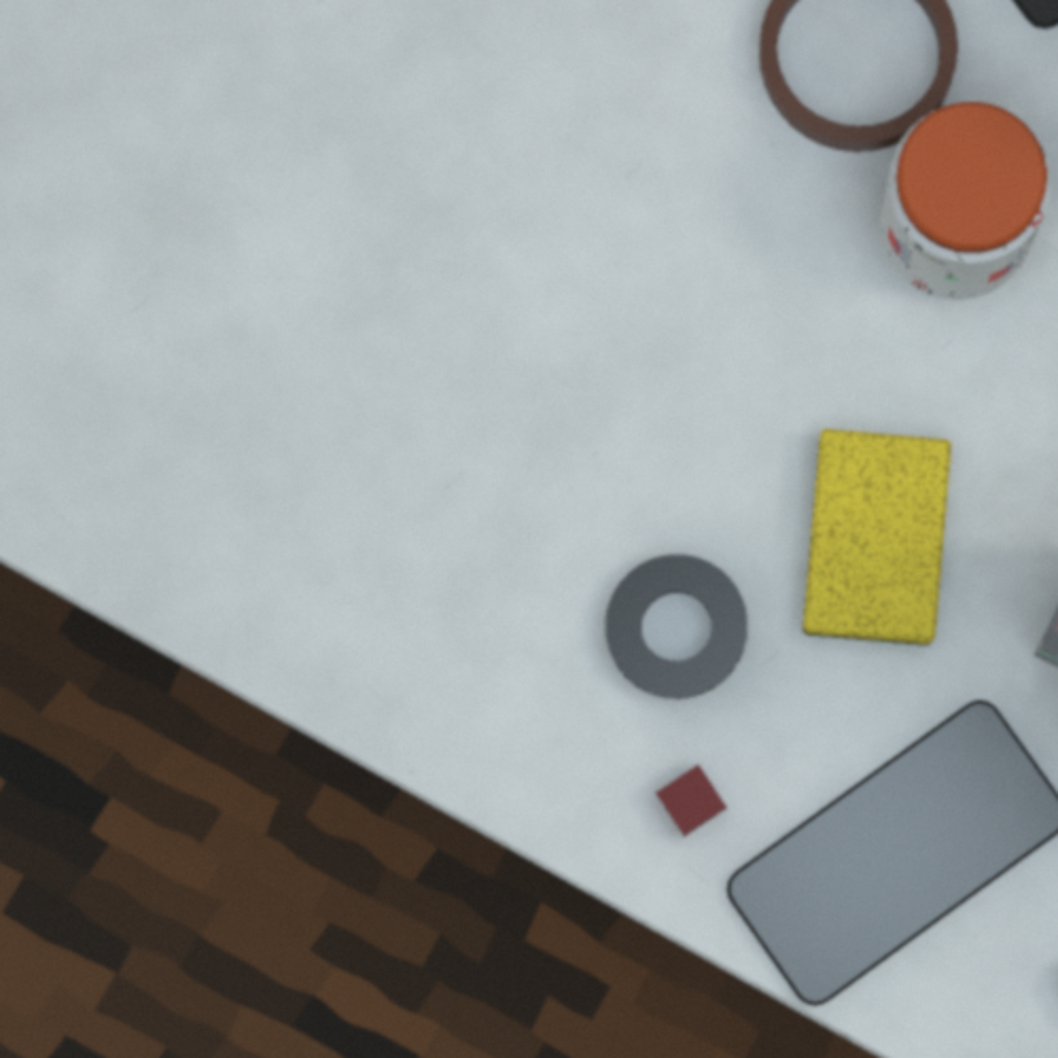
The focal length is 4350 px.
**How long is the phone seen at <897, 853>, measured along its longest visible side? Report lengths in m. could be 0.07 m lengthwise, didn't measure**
It comes to about 0.15 m.

